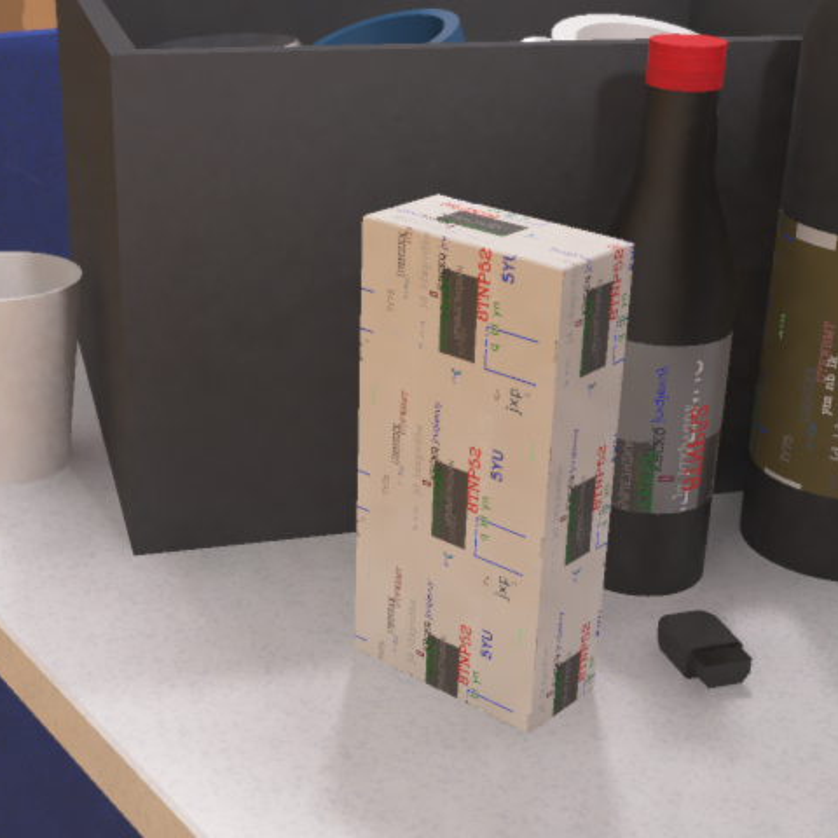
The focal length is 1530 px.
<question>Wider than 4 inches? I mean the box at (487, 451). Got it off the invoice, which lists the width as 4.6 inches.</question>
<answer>Yes.</answer>
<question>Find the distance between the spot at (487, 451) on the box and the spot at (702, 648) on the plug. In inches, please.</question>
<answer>6.3 inches.</answer>
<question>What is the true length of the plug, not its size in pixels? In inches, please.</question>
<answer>1.8 inches.</answer>
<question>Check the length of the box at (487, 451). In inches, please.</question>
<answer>8.8 inches.</answer>
